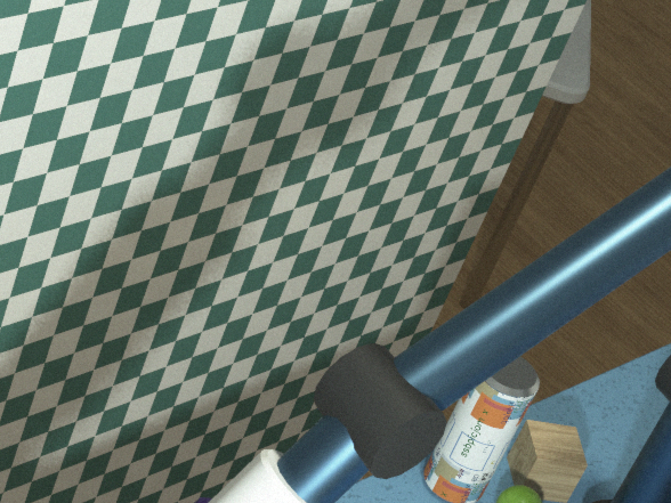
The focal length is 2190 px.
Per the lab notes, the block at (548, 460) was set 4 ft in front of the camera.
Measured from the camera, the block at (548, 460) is 4 ft away.
